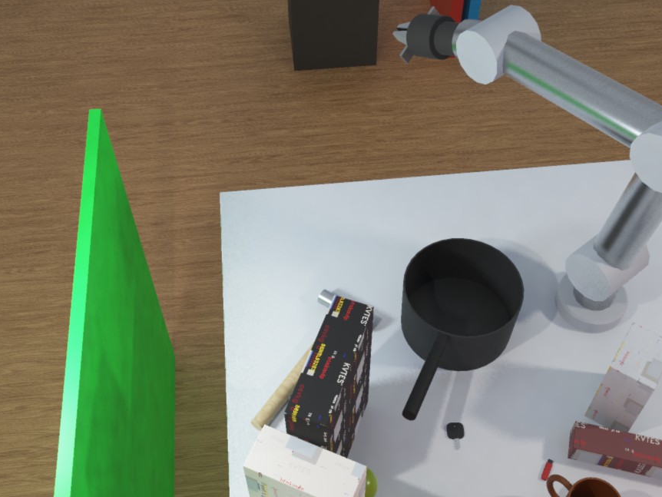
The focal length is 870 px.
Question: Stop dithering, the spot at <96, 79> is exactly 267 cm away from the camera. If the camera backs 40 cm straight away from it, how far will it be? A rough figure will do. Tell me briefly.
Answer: It works out to 307 cm.

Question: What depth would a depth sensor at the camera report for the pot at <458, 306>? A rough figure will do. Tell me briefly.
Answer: That's 146 cm.

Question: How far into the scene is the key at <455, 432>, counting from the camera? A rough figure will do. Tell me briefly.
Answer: 132 cm.

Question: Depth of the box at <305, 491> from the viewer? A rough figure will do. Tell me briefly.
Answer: That's 105 cm.

